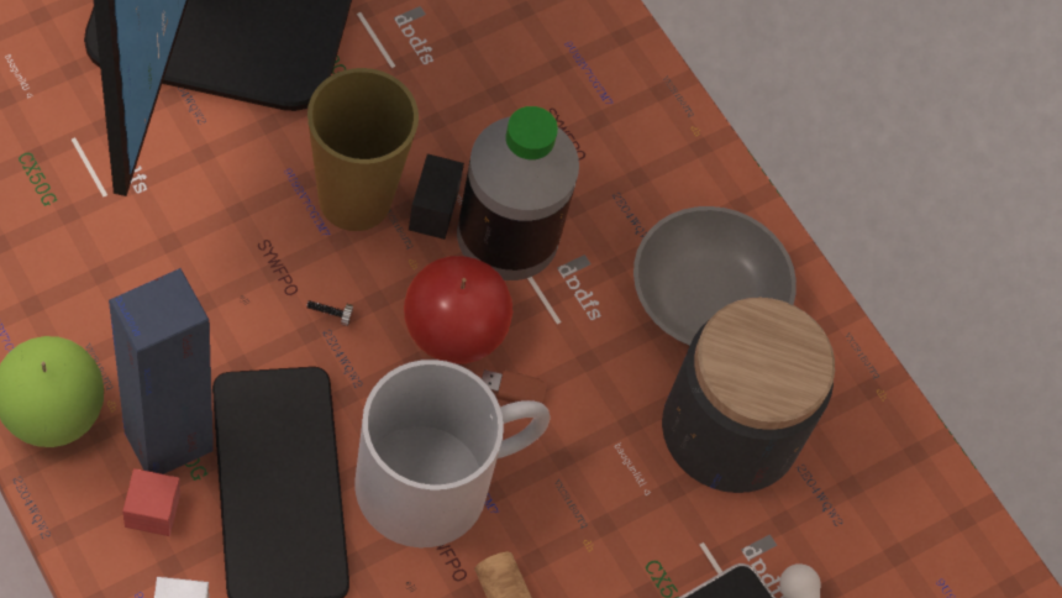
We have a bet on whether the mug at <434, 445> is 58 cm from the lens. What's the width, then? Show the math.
Distance from the camera ≈ 129.9 cm
Endpoints: (368, 397), (487, 488)
Size in the image = √((487 - 368)² + (488 - 397)²) = 150 px
Focal length ≈ 2220 px
Real size = distance from the camera · size in the image / focal length = 129.9 · 150 / 2220 = 8.8 cm
